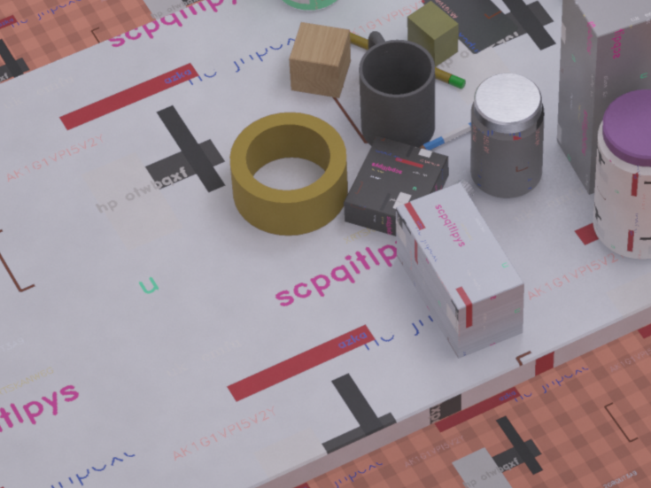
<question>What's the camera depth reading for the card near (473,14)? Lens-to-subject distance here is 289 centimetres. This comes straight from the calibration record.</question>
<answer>The answer is 289 centimetres.</answer>
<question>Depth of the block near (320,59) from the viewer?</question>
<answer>280 centimetres.</answer>
